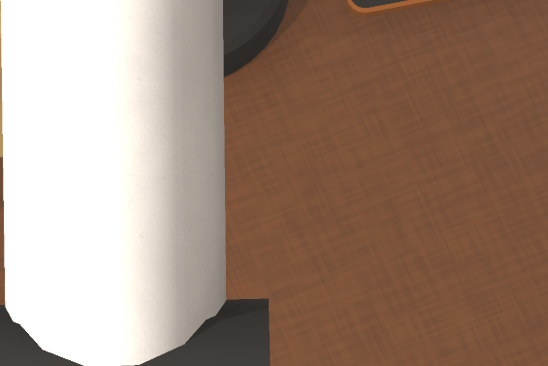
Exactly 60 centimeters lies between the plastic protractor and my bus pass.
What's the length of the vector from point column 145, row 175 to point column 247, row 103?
66 centimeters
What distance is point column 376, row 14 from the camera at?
165 centimeters
